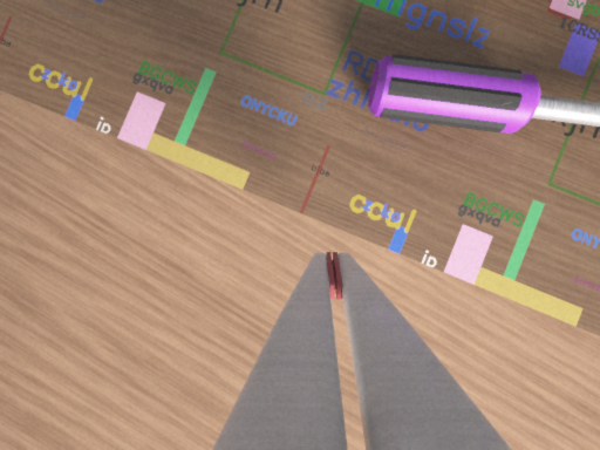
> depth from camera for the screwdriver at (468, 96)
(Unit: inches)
around 5.2 inches
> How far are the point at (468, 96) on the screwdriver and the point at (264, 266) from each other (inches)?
around 4.7 inches
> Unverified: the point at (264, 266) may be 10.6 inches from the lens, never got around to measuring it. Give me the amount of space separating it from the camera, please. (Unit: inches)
around 6.2 inches
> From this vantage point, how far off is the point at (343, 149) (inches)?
around 6.3 inches
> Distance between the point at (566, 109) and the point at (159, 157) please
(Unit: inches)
around 7.5 inches
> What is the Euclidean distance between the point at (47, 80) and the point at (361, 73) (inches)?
around 6.3 inches
